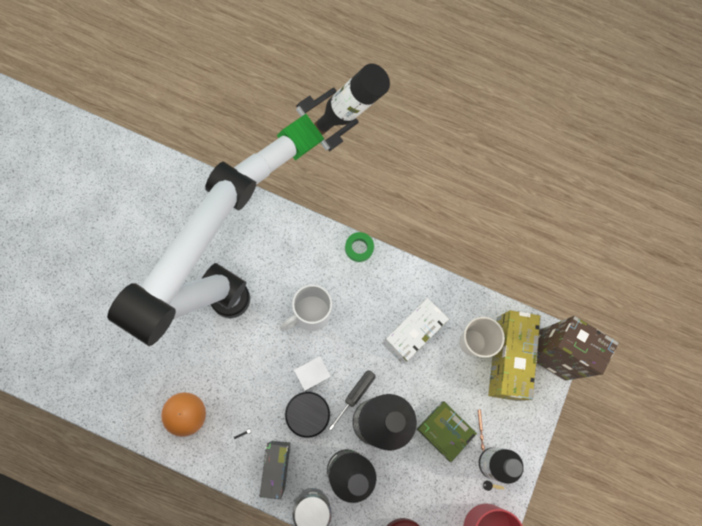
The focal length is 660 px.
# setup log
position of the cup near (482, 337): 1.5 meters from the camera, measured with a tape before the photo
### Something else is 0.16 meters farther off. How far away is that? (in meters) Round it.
That would be 1.66 meters.

